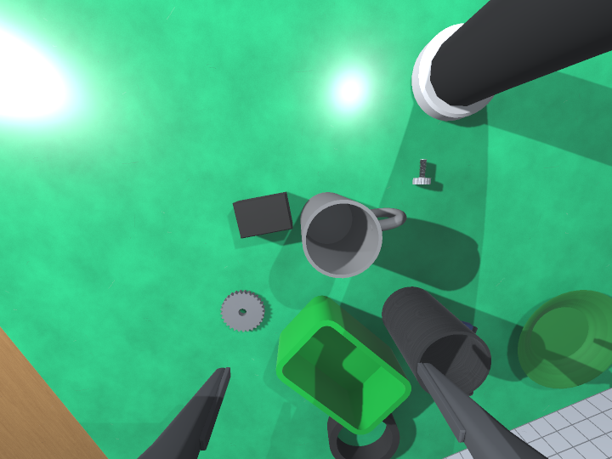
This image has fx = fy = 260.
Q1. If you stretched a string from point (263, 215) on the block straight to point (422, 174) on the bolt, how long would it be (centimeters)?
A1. 18.5 cm.

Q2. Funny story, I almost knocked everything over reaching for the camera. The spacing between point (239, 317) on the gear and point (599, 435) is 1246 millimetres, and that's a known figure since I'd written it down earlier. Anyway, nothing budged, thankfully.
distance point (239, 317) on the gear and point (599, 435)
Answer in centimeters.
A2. 124.6 cm.

